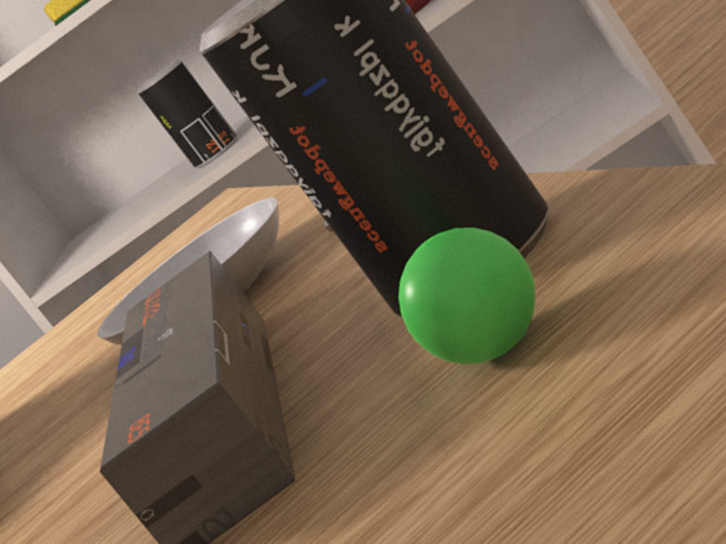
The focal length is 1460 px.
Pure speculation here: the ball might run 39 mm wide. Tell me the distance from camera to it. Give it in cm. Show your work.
Real size ≈ 3.9 cm
Edges: (406, 265), (528, 326)
Apparent size = √((528 − 406)² + (326 − 265)²) = 136 px
Distance from the camera = focal length × real size ÷ apparent size = 1460 × 3.9 ÷ 136 = 41.9 cm
